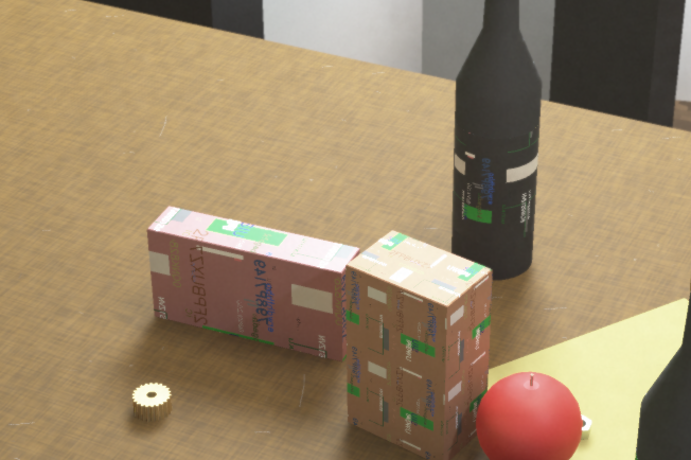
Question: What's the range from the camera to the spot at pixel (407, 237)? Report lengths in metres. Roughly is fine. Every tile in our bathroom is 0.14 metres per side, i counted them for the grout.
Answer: Around 1.4 metres

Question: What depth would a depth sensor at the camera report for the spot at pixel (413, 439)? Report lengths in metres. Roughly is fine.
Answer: Around 1.4 metres

